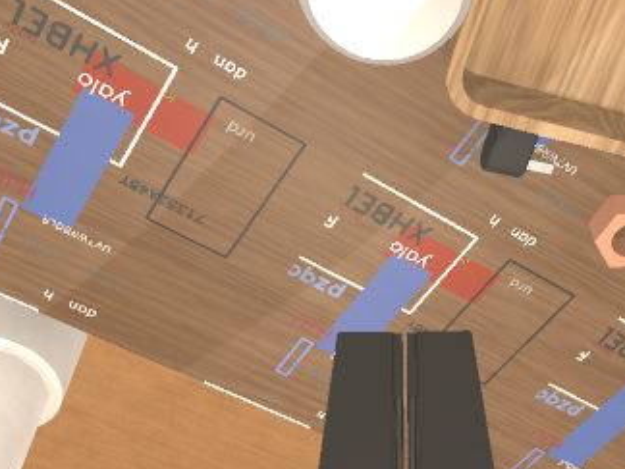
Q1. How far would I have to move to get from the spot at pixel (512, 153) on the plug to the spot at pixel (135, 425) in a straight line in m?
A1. 1.47 meters.

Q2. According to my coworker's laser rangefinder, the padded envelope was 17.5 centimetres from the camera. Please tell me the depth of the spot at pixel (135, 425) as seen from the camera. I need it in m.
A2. 1.816 meters.

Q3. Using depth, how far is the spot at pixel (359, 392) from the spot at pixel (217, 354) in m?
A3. 0.475 meters.

